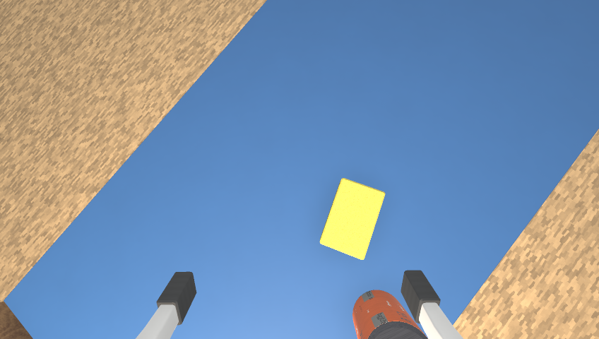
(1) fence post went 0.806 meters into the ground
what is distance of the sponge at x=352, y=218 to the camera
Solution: 0.348 meters
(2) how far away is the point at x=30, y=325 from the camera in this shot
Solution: 0.409 meters
